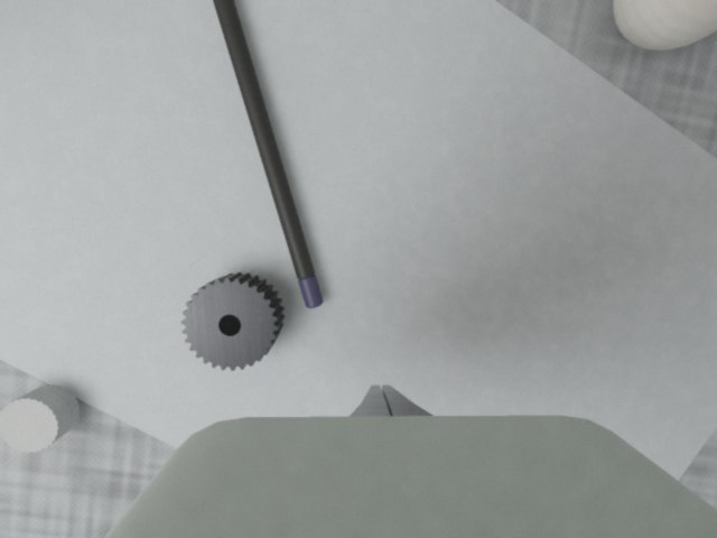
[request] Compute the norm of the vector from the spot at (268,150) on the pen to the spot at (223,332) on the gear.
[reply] My estimate is 0.07m.
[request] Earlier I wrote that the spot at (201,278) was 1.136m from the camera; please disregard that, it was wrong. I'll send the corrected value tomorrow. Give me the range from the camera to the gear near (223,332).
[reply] The camera is 0.137m from the gear near (223,332).
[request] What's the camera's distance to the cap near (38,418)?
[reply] About 0.141m.
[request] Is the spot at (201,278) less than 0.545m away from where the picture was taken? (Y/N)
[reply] Y.
